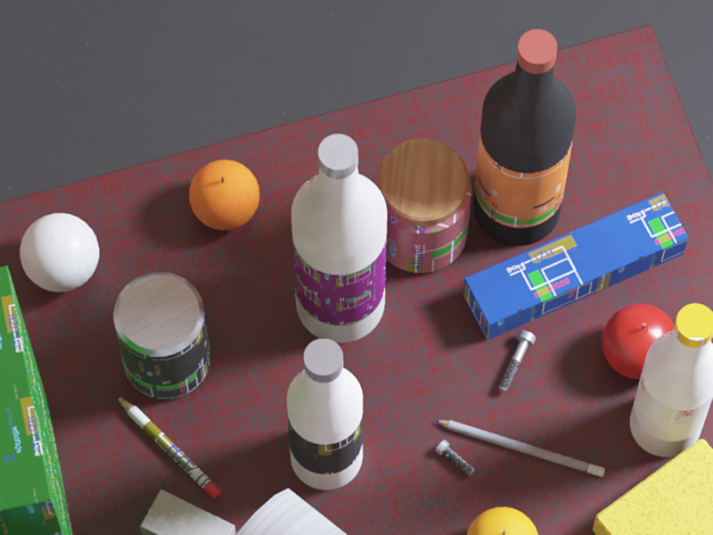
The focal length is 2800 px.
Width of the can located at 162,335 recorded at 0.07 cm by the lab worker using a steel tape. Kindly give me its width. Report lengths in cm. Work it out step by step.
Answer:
0.07 cm can't be right, so I'll go by the picture.
Depth ≈ 227.8 cm
Edges: (118, 344), (206, 327)
Apparent span = √((206 - 118)² + (344 - 327)²) = 90 px
True span = depth × apparent span / focal length = 227.8 × 90 / 2800 = 7.3 cm
